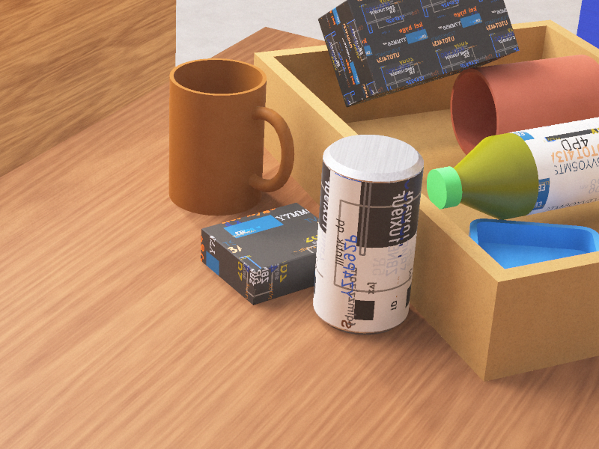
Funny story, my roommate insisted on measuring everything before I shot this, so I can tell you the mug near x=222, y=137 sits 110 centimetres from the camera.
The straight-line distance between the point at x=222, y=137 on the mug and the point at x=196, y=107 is 3 centimetres.
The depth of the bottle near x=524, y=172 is 107 centimetres.
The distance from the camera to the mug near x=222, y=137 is 110 centimetres.
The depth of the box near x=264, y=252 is 102 centimetres.
